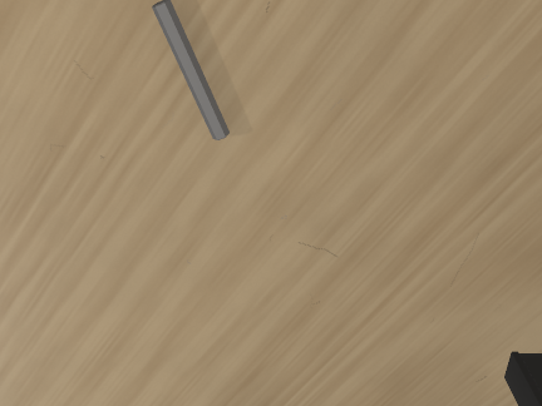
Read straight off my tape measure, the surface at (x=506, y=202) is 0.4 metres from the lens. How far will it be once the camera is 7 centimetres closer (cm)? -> 33 centimetres.
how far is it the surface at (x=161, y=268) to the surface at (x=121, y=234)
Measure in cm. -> Around 3.7 centimetres.
